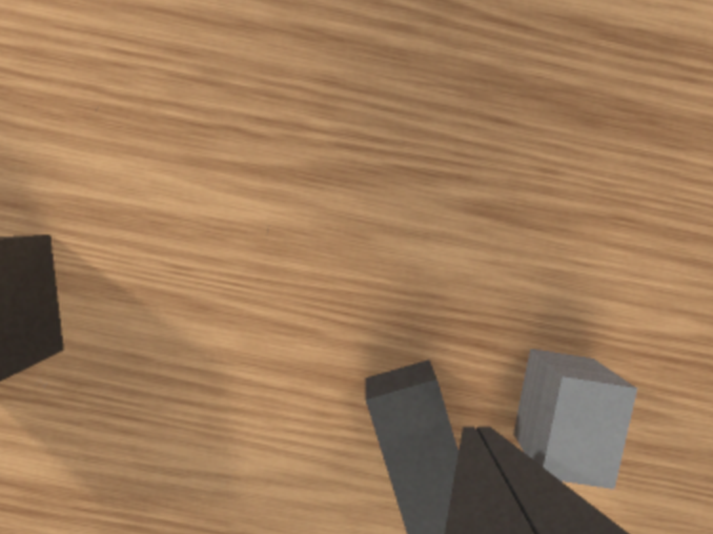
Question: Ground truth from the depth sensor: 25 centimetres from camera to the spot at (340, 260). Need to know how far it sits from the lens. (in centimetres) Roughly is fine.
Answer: 25

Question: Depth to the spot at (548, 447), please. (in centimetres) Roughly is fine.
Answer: 22

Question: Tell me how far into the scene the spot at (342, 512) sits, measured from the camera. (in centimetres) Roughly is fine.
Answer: 27

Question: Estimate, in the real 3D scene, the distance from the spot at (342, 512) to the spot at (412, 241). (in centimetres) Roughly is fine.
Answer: 14

